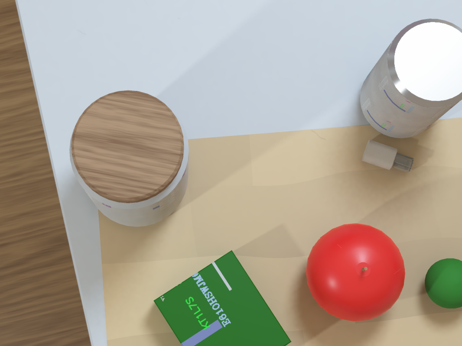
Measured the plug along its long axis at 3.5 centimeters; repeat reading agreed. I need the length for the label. 3.5 centimeters
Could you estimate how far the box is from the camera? 67 centimeters
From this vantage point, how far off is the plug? 70.2 centimeters
